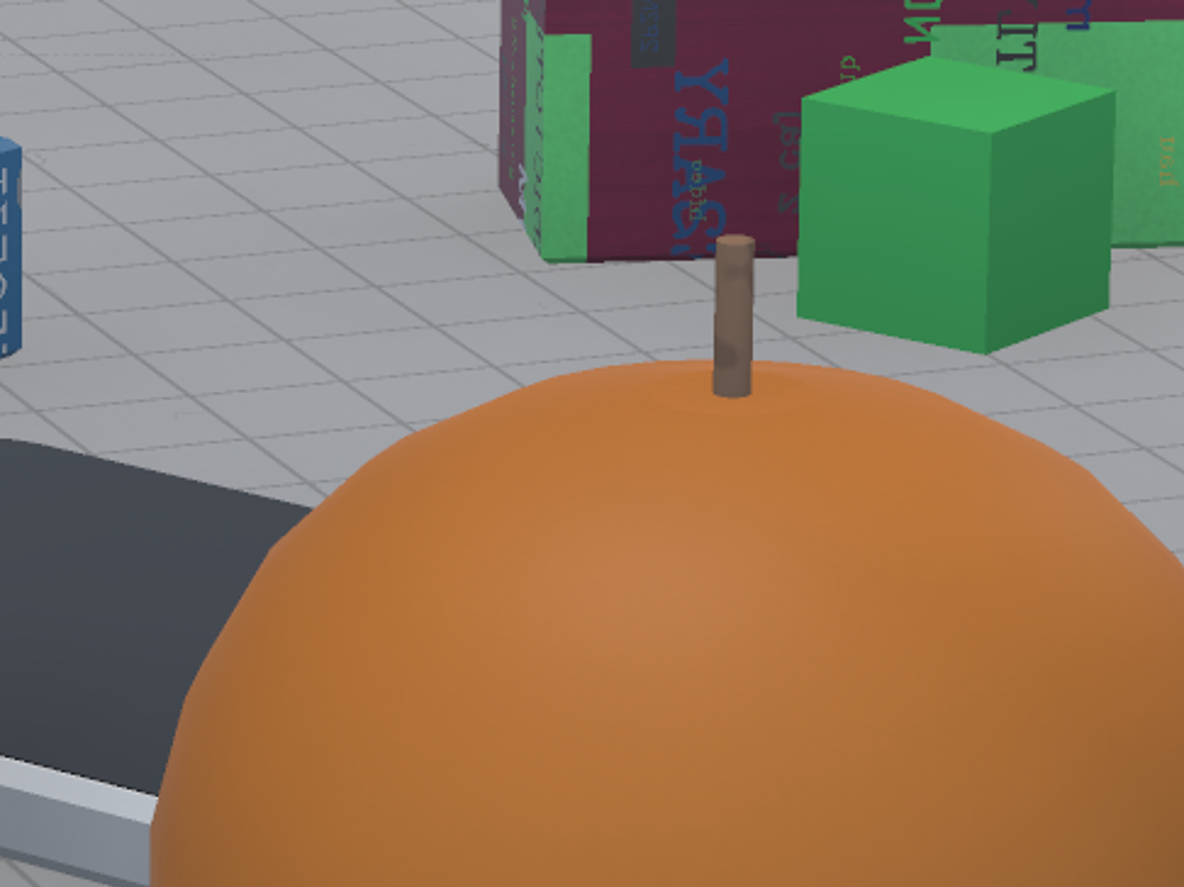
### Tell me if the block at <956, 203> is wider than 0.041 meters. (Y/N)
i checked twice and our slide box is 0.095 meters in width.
N.

